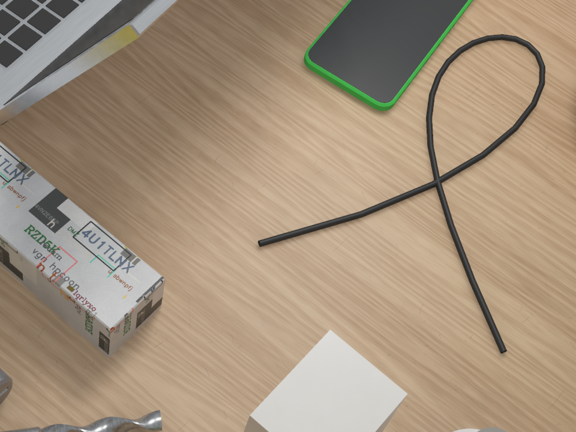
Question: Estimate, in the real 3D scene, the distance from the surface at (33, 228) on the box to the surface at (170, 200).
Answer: around 104 millimetres

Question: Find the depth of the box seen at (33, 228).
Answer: around 671 millimetres

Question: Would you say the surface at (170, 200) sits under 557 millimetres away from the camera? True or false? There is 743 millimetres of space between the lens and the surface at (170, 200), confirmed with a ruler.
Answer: false

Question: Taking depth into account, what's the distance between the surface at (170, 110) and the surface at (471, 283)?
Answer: around 233 millimetres

